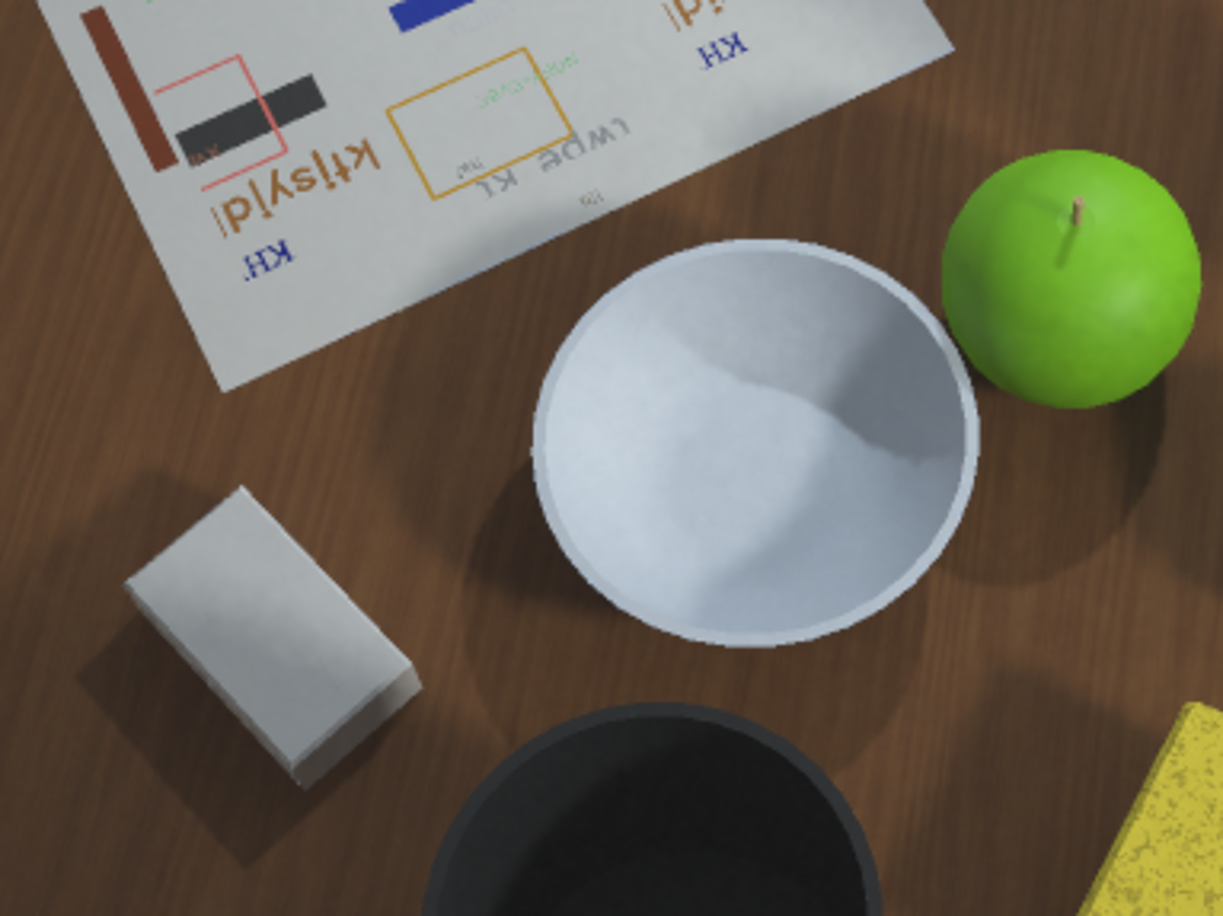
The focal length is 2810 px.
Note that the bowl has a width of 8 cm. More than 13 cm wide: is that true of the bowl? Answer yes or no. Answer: no
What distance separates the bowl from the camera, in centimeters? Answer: approx. 53 cm
